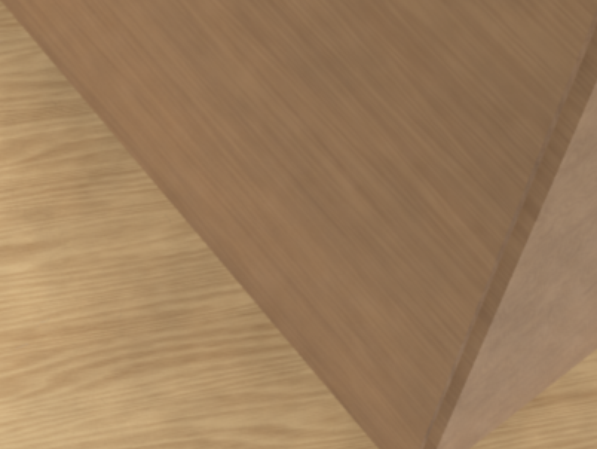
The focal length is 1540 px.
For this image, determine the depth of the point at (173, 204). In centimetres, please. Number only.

91.3

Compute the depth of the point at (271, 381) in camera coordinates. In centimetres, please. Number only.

86.9

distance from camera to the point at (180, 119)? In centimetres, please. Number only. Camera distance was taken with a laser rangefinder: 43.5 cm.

43.5

